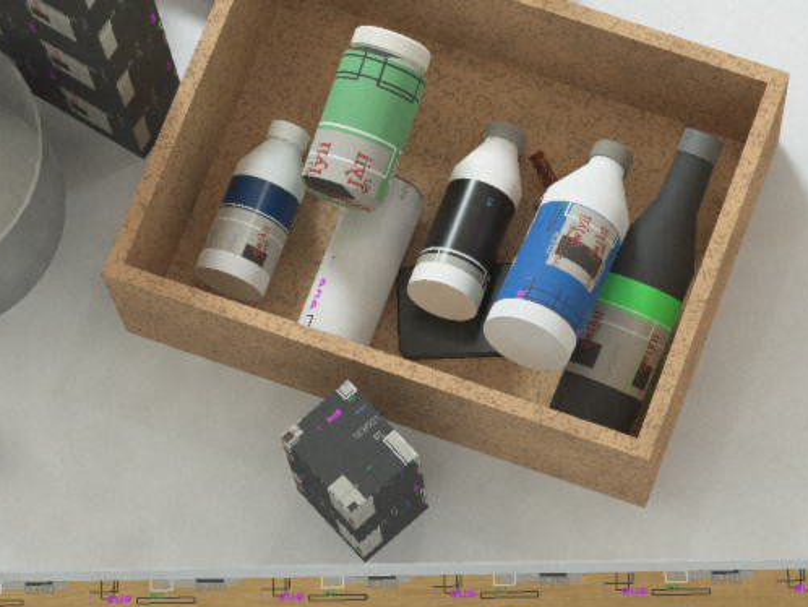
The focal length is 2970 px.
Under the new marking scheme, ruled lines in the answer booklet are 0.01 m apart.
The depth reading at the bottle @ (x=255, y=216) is 2.13 m.
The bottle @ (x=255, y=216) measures 0.05 m across.
